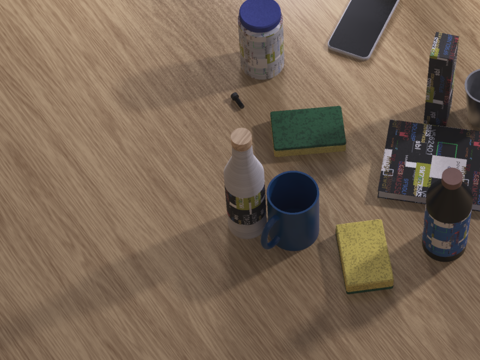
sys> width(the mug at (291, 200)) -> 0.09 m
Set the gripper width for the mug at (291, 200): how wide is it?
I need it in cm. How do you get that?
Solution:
Physical size = 9.0 cm (given)
There's nothing to calculate: the width is 9.0 cm.
